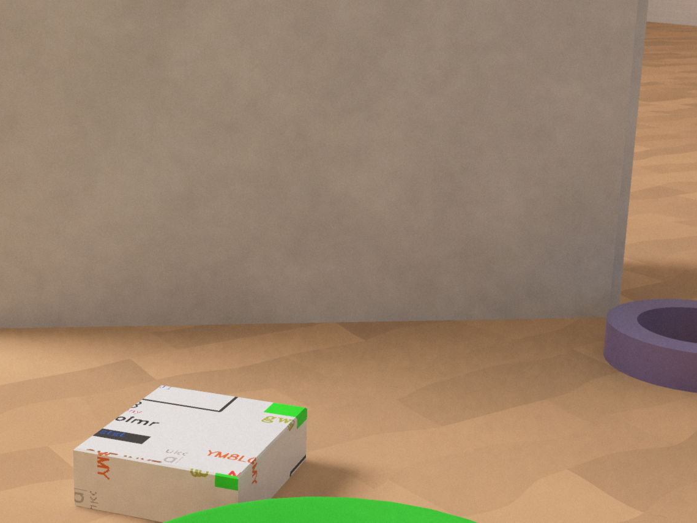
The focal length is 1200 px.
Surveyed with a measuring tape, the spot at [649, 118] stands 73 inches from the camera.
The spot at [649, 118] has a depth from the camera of 73 inches.
